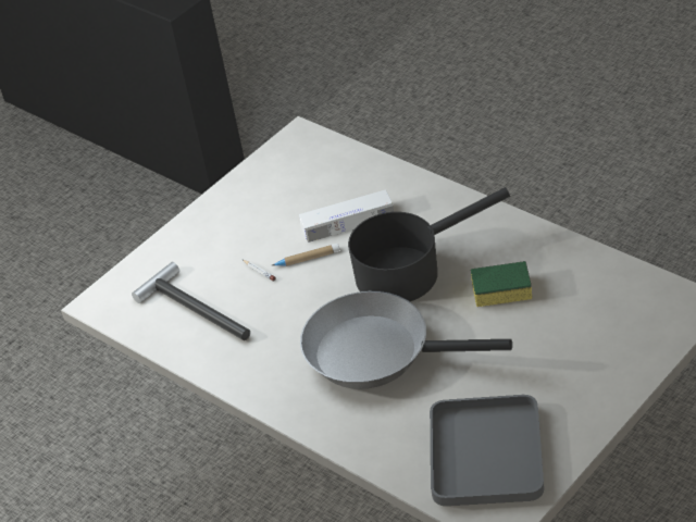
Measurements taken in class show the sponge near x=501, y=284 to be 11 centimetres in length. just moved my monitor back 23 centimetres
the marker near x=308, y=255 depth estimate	344 centimetres
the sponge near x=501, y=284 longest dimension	11 centimetres
